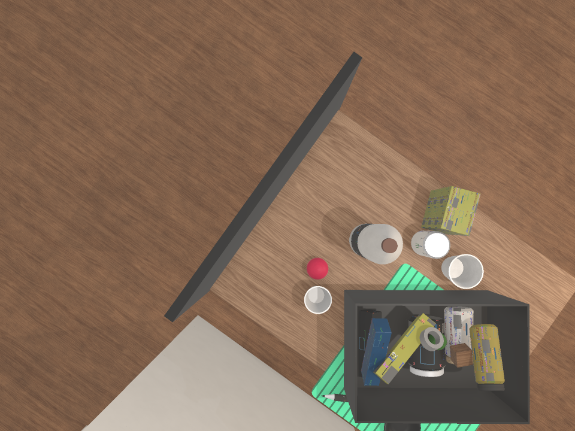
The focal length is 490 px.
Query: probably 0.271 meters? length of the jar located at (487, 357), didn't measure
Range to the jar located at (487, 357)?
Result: Roughly 1.07 meters.
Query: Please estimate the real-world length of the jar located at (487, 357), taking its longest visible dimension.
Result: Roughly 0.14 meters.
